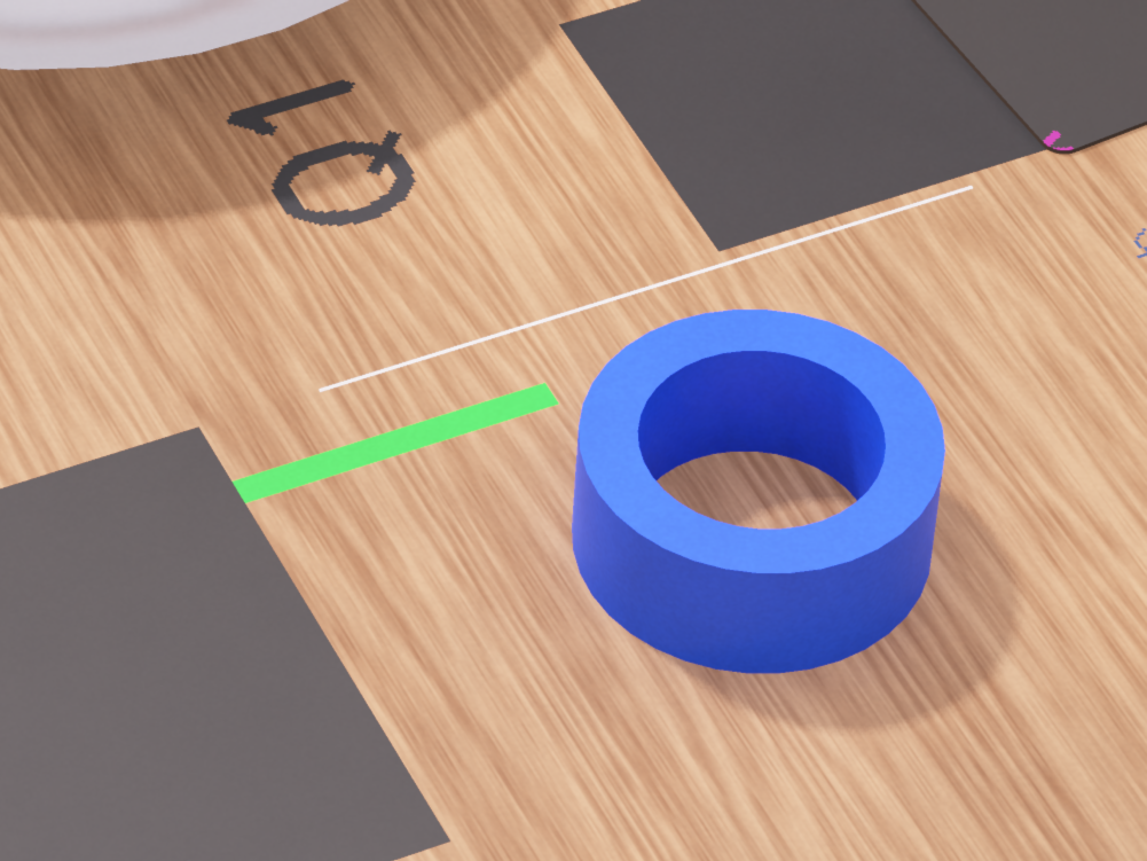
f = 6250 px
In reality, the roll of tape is 46 mm wide.
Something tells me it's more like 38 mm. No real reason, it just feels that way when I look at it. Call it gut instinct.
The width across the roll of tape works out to 46 mm.
